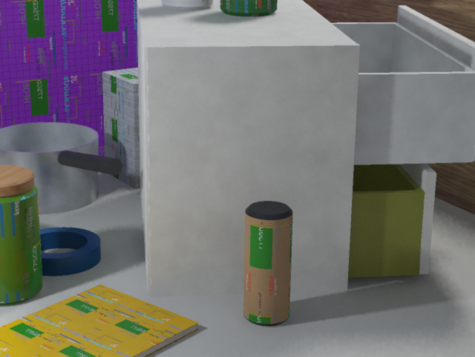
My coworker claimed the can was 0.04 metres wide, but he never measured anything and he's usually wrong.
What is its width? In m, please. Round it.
0.05 metres
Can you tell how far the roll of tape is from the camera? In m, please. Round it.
1.24 metres
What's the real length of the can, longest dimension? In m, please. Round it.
0.14 metres
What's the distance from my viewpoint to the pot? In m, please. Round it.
1.44 metres
